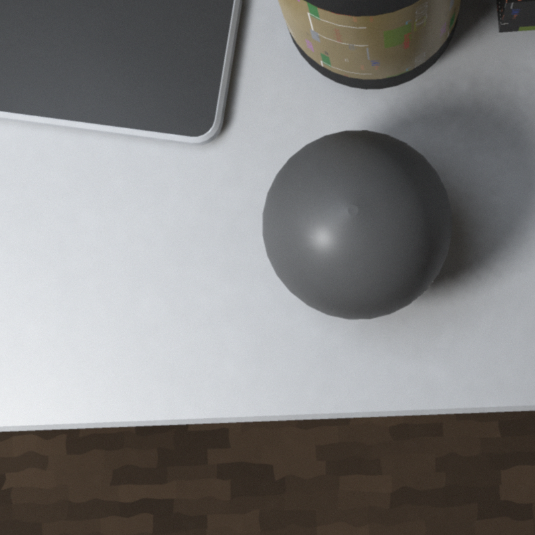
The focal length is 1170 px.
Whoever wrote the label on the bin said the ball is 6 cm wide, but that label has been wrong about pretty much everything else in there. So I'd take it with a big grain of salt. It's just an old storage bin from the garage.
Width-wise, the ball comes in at 6.4 cm.
